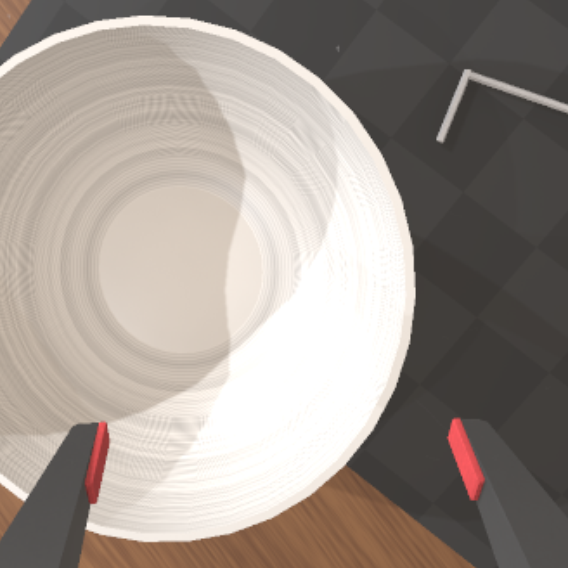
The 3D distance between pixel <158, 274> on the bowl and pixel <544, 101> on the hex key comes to 17 centimeters.
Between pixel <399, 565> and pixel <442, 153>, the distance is 17.6 centimeters.
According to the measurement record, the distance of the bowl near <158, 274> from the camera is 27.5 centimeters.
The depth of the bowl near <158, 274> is 27.5 centimeters.
